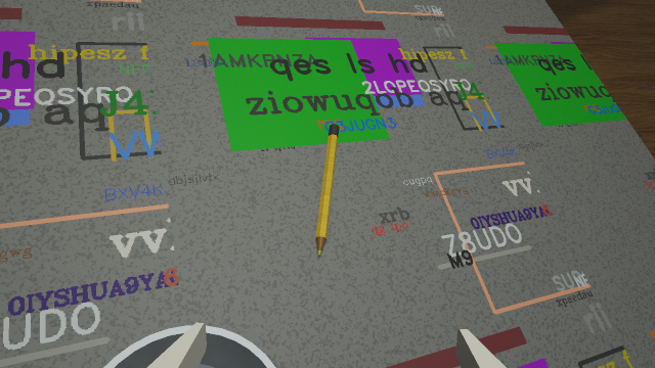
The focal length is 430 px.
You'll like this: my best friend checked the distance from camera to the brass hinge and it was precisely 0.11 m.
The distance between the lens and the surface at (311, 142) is 0.387 m.
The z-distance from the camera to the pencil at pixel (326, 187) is 0.359 m.
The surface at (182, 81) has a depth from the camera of 0.38 m.
